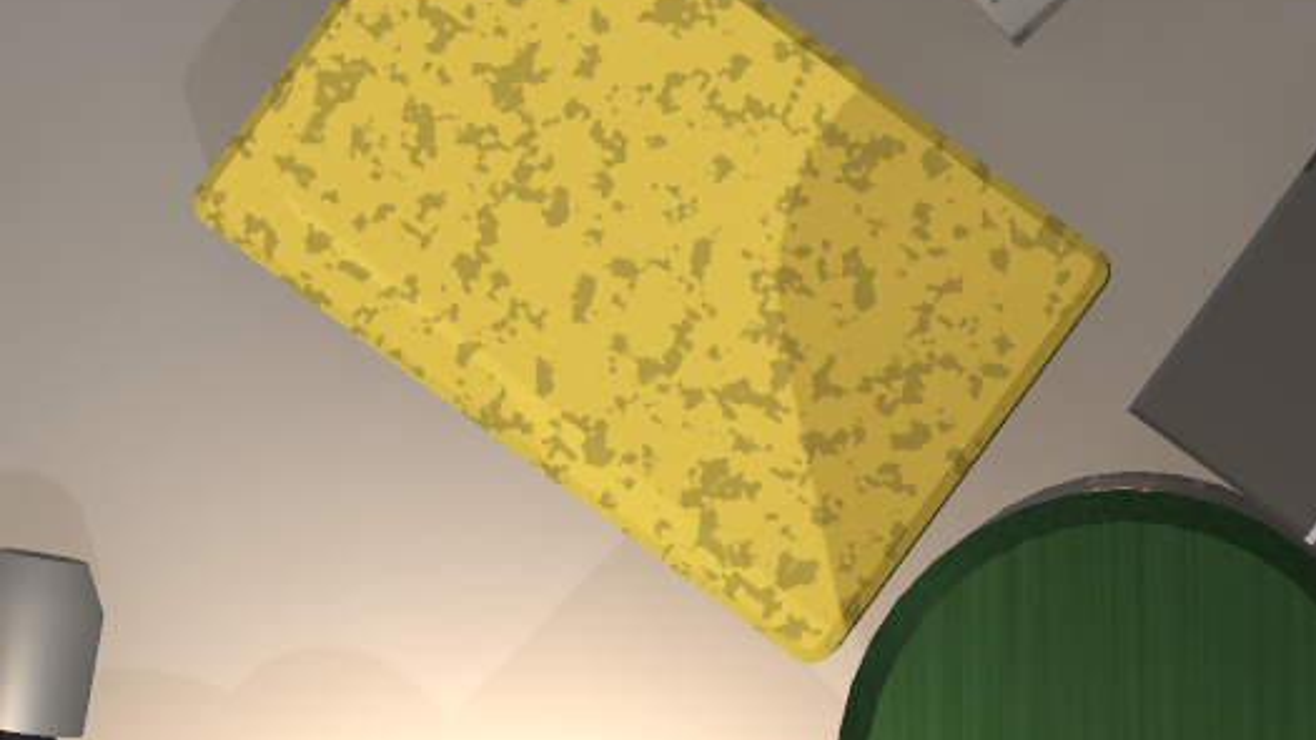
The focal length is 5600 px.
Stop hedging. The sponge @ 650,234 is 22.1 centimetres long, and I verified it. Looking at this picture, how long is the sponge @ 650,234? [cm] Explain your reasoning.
Physical size = 22.1 cm (given)
There's nothing to calculate: the length is 22.1 cm.
